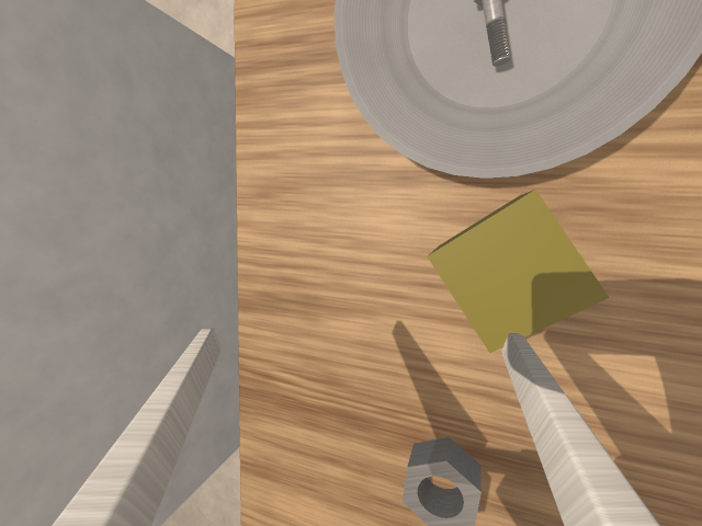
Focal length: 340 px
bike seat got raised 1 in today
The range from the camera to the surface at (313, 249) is 8 in.
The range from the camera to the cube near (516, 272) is 5 in.
